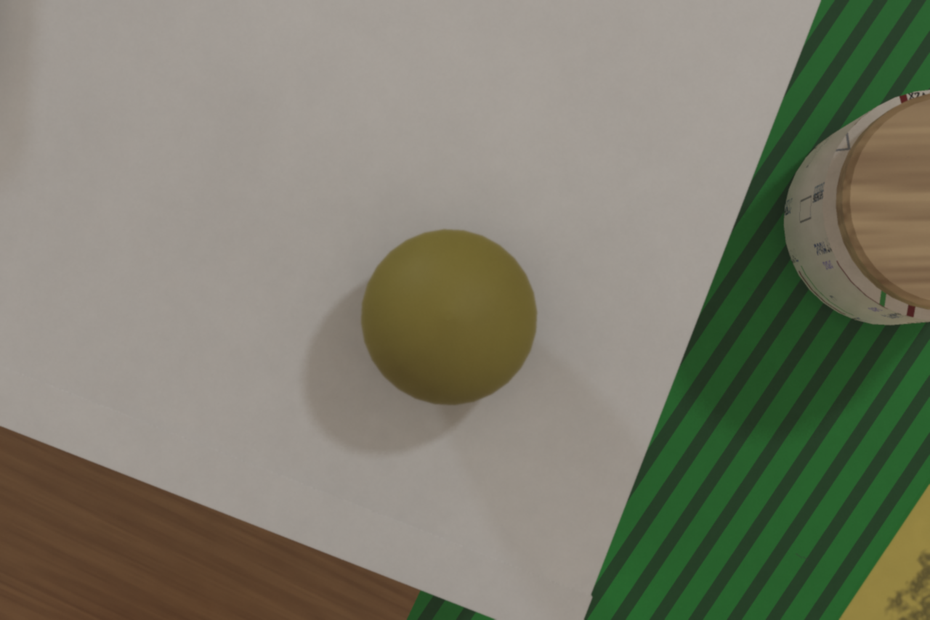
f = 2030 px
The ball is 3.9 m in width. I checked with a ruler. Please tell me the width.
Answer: Roughly 3.9 cm. The 3.9 m figure must have the wrong number or unit.
